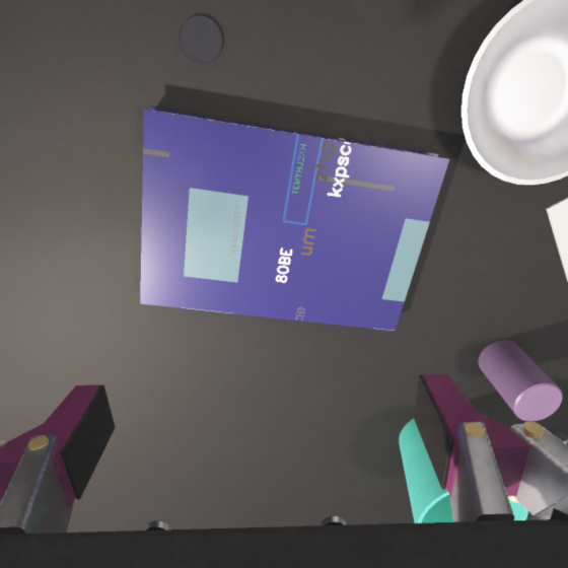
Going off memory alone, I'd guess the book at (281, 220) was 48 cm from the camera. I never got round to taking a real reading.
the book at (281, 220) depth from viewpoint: 29.1 cm
